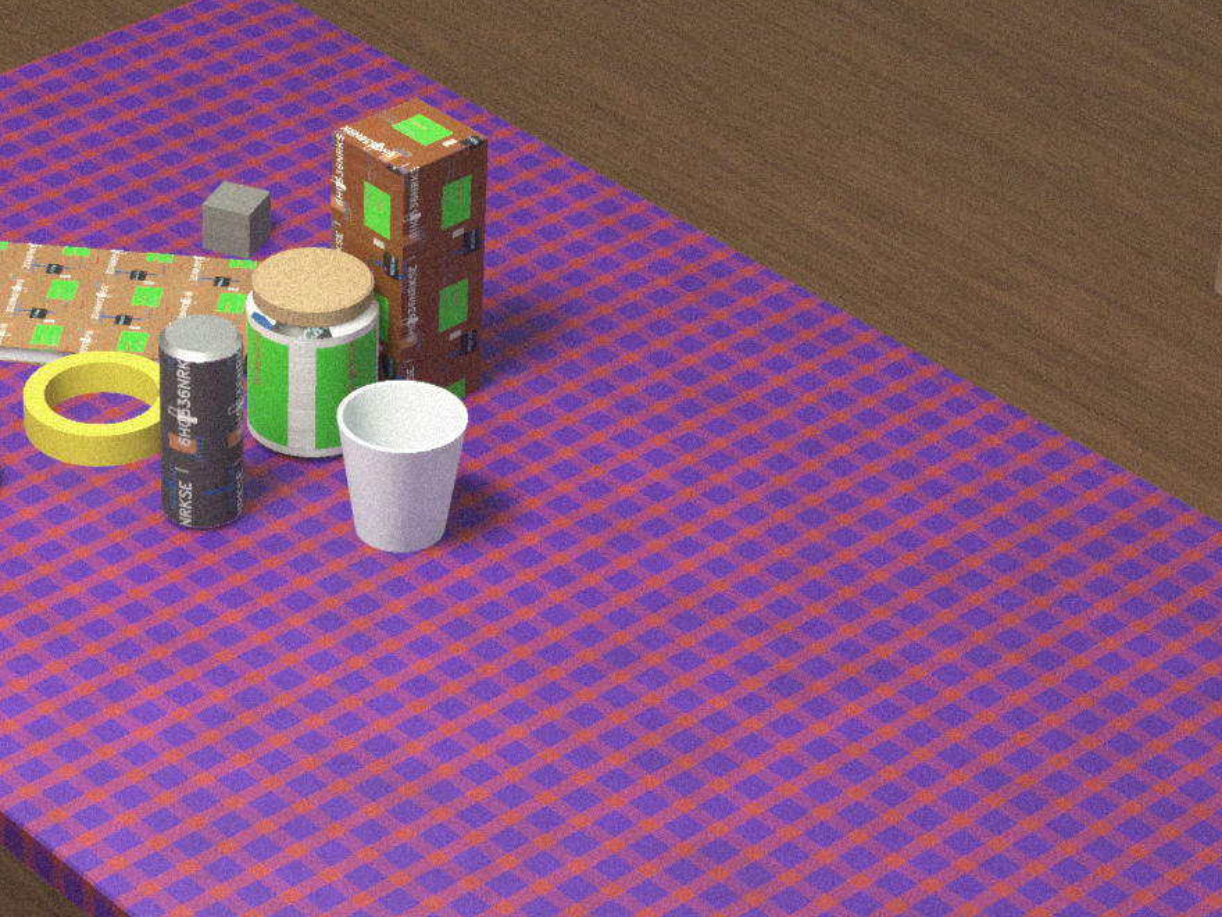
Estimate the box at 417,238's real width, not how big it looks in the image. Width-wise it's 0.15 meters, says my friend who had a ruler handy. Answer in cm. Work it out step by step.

Actual size = 15.0 cm (from the question)
So the width is 15.0 cm.
